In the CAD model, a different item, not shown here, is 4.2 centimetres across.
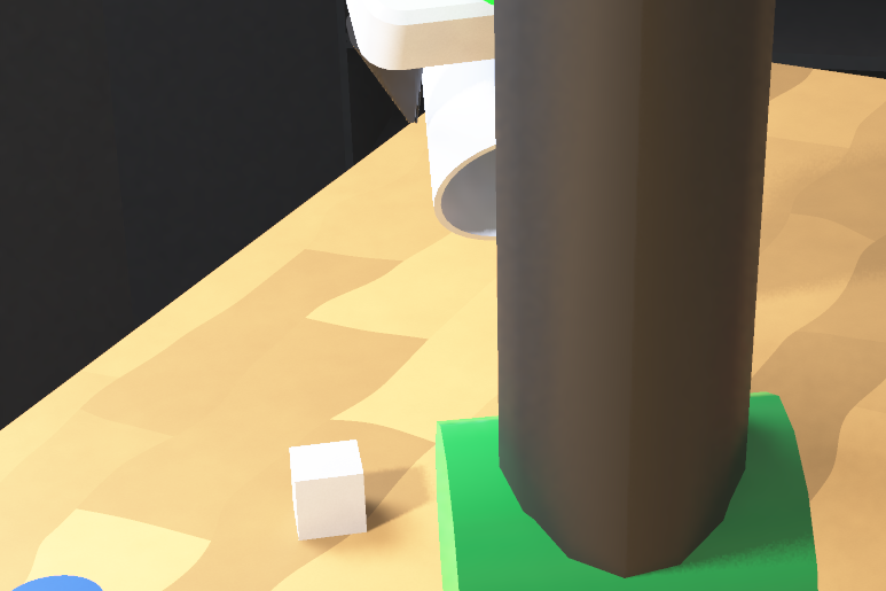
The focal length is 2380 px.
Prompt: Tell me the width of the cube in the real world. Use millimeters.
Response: The cube has a width of 28mm.

